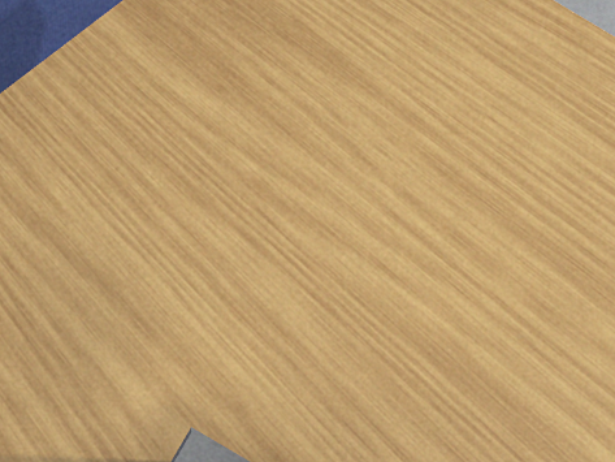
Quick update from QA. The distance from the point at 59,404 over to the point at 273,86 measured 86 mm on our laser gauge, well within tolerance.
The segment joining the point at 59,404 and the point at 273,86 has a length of 86 mm.
